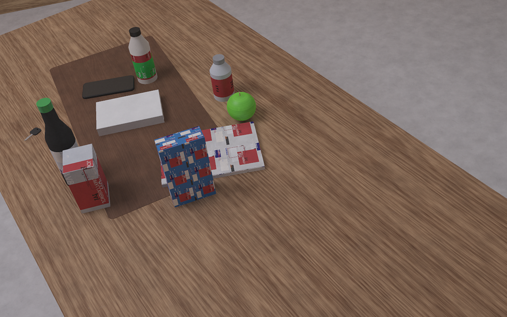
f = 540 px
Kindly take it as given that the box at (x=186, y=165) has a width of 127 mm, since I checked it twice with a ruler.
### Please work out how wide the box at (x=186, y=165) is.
127 mm

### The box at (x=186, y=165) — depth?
1477 mm

